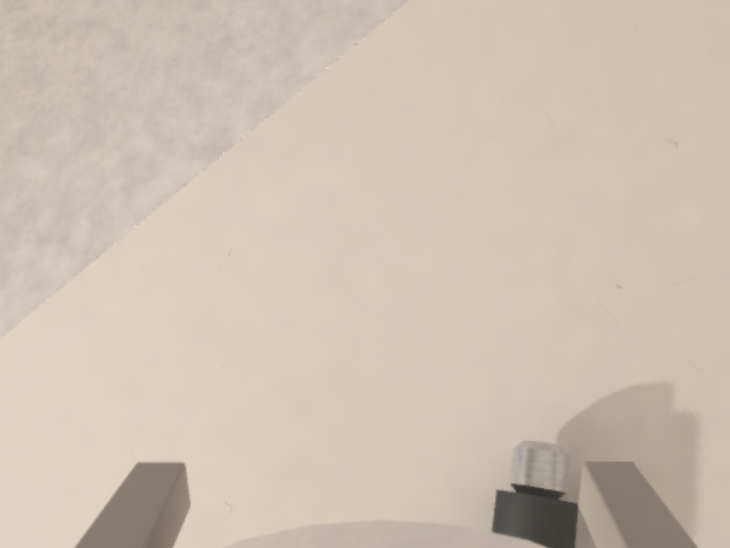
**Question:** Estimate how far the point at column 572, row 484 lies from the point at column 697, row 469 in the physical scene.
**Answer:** ~0.033 m.

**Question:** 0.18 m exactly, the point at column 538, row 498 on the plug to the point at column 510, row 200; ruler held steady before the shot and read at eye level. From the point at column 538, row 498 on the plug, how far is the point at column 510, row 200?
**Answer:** 0.18 m.

